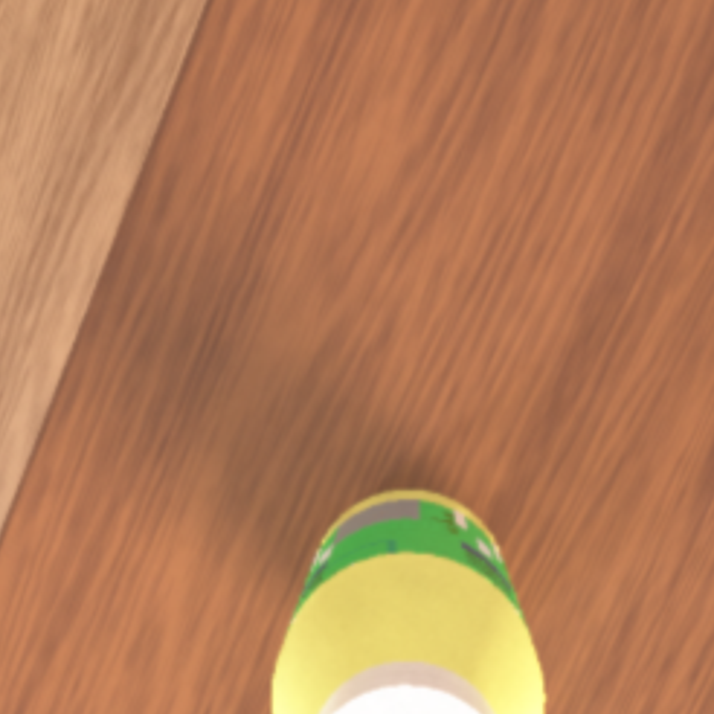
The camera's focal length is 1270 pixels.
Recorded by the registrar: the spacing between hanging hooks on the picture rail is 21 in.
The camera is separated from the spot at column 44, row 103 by 39.8 in.
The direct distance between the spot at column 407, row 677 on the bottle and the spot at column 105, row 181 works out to 34.4 in.
